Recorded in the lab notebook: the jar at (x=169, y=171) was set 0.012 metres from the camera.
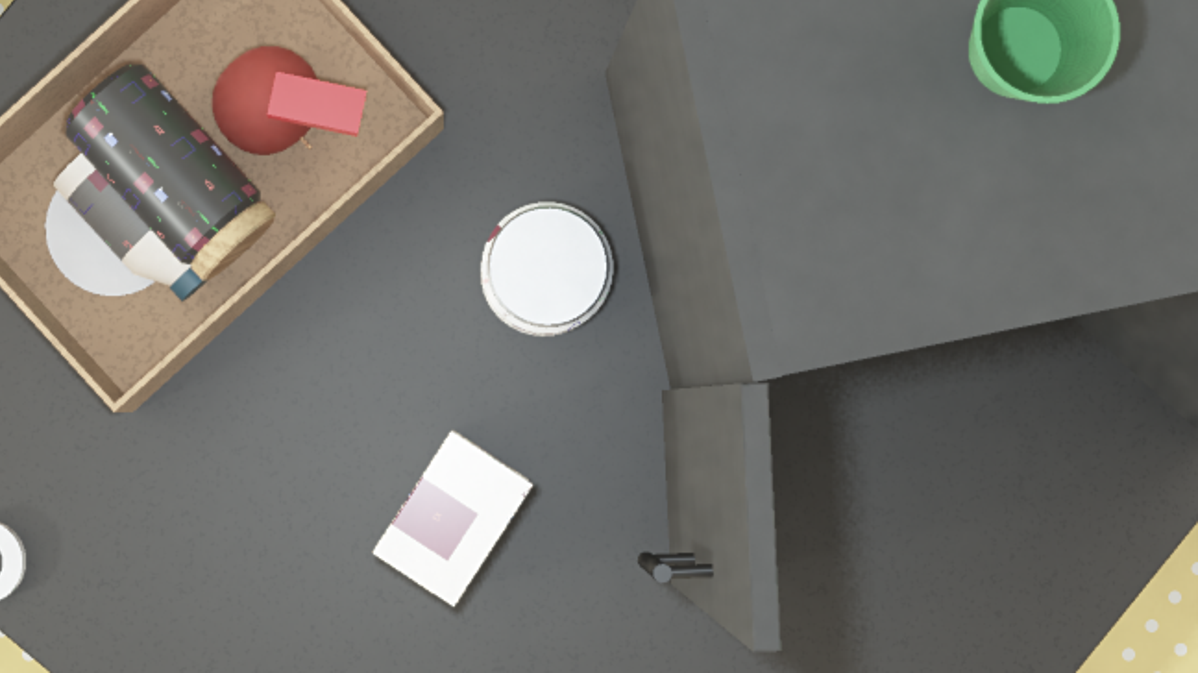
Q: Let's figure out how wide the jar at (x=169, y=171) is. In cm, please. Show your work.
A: 0.012 metres can't be right, so I'll go by the picture.
Depth ≈ 204.2 cm
Endpoints: (129, 206), (207, 135)
Size in pixels = √((207 − 129)² + (206 − 135)²) = 105 px
Focal length ≈ 3000 px
Physical size = depth × size in pixels ÷ focal length = 204.2 × 105 ÷ 3000 = 7.1 cm
